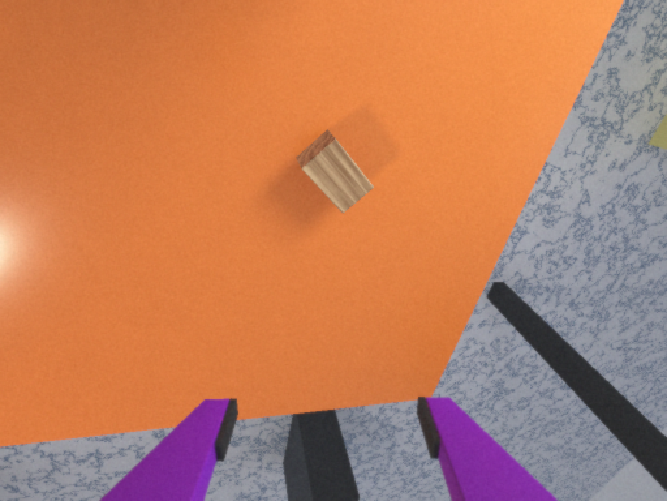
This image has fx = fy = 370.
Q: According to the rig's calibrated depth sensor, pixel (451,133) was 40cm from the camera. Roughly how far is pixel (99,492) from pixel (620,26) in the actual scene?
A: 331.7cm
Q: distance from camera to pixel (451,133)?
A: 40cm
